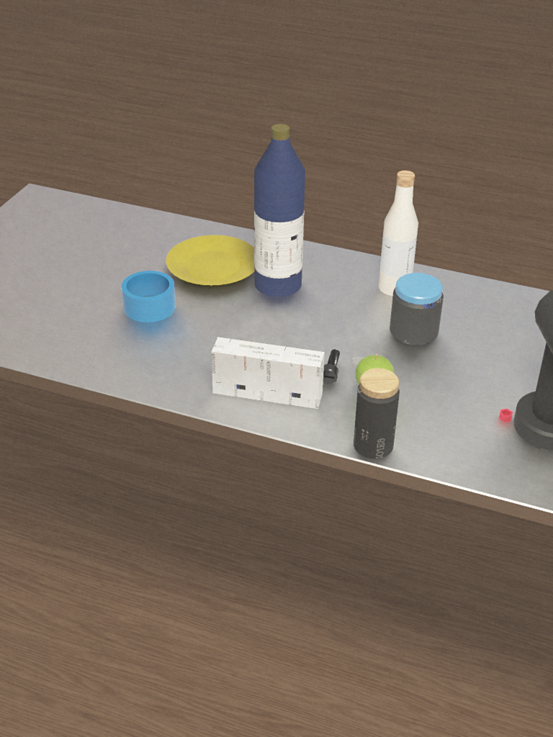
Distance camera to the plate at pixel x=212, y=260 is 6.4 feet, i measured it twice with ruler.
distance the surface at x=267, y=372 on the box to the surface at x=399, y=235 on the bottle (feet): 1.3
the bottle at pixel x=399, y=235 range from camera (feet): 5.9
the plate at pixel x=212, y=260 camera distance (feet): 6.4
